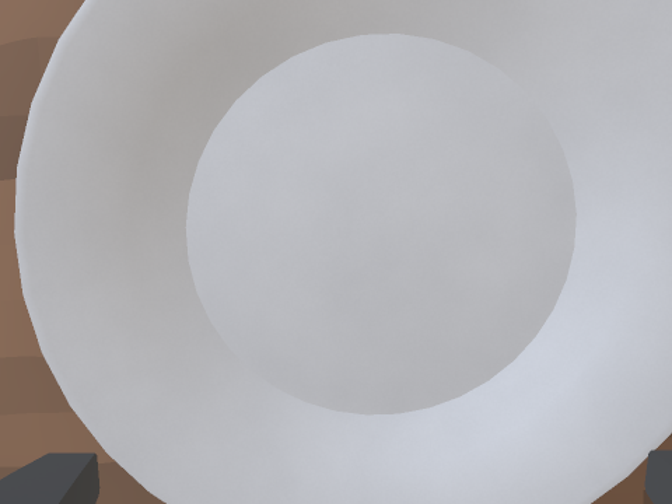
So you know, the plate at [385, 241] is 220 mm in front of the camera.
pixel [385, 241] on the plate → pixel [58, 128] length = 102 mm
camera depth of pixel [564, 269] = 225 mm
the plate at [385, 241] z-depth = 220 mm
